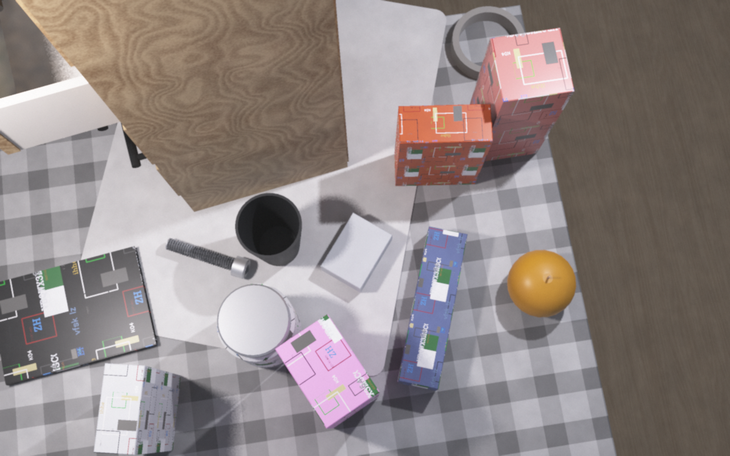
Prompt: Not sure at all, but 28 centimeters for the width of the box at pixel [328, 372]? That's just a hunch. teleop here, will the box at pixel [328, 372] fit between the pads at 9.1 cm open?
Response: yep

